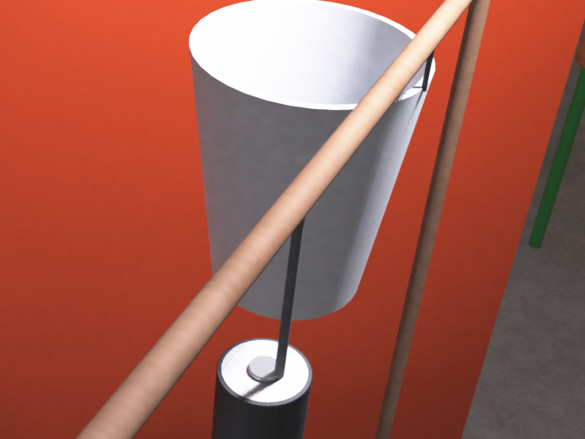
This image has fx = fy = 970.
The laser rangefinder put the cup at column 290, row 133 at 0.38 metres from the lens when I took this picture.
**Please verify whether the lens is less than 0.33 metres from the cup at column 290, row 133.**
No

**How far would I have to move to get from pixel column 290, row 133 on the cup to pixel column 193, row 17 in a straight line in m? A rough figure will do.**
0.33 metres

